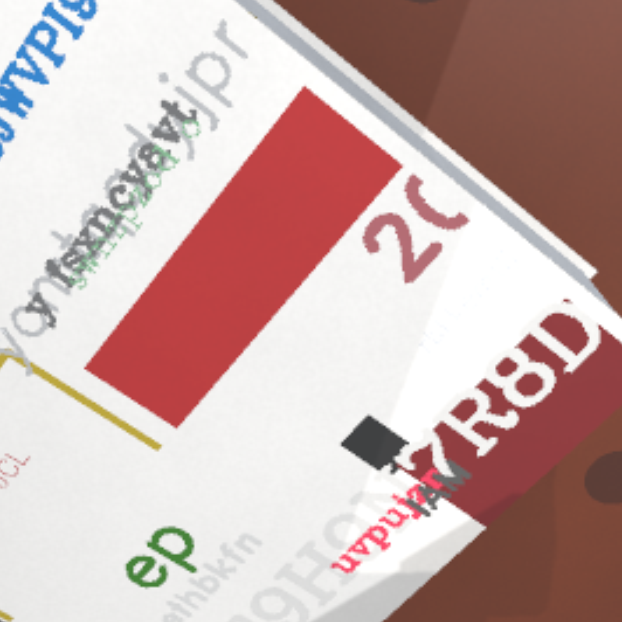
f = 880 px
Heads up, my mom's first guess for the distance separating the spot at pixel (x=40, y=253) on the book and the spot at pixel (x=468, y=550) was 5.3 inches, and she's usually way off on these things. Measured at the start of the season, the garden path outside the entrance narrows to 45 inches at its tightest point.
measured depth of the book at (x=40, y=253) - 4.4 inches
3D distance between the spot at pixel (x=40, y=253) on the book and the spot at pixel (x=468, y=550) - 4.2 inches
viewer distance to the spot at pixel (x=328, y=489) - 5 inches
